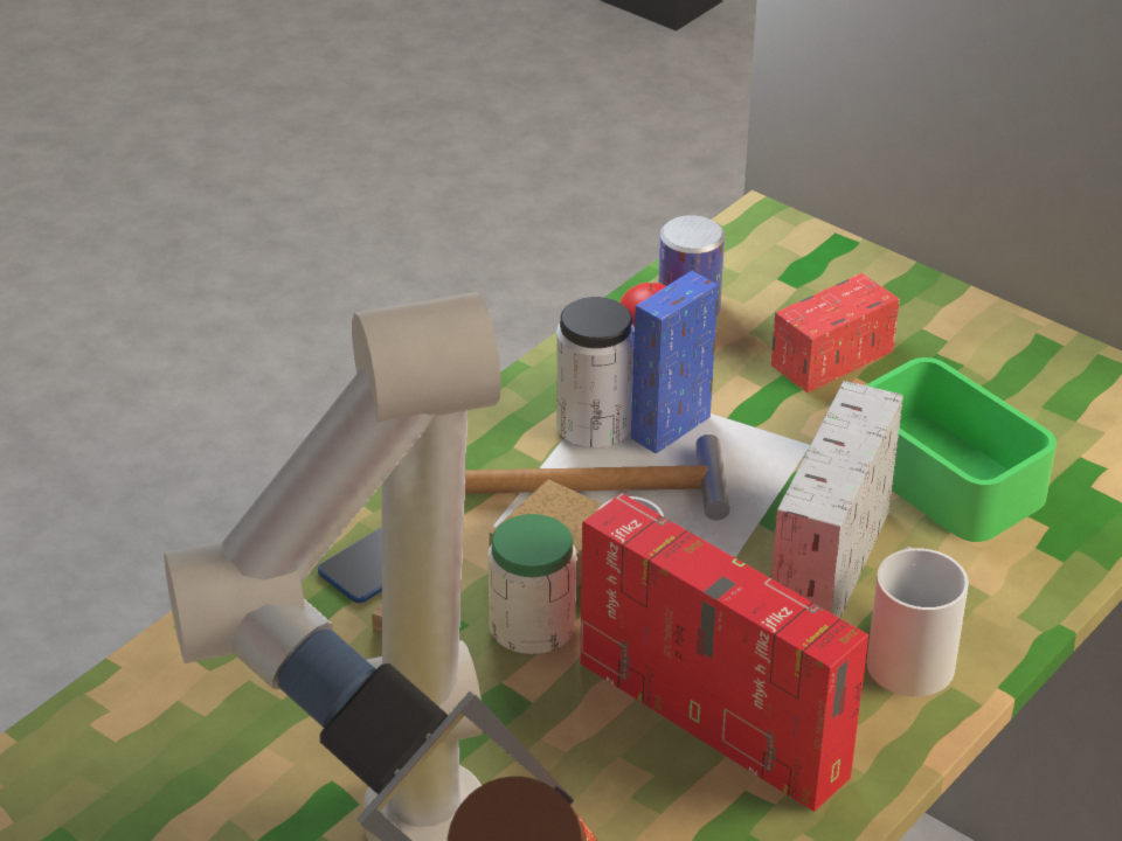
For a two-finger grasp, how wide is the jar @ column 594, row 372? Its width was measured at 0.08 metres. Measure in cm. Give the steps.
Physical size = 8.0 cm (as stated)
So the width is 8.0 cm.
